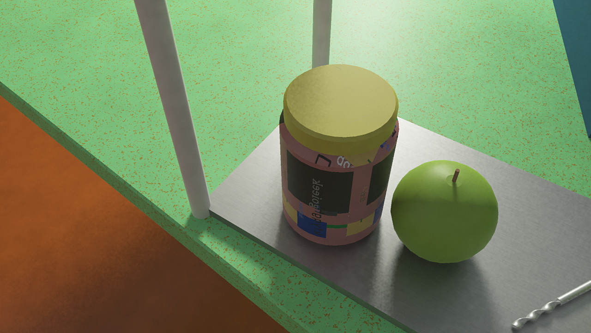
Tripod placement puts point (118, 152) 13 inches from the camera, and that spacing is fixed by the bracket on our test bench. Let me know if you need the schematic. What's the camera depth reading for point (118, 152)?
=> 13 inches.
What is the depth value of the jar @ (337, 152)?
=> Roughly 8.6 inches.
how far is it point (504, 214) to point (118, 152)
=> Roughly 9.5 inches.
